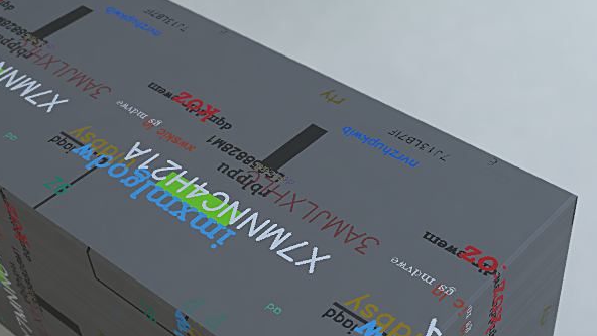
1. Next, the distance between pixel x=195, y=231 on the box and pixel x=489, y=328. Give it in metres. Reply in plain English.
Measured point to point, pixel x=195, y=231 on the box and pixel x=489, y=328 are 0.062 meters apart.
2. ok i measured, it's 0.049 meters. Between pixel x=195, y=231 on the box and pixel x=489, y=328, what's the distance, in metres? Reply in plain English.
The segment joining pixel x=195, y=231 on the box and pixel x=489, y=328 has a length of 0.049 meters.
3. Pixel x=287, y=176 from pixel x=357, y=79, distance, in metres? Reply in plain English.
Pixel x=287, y=176 and pixel x=357, y=79 are 0.12 meters apart.
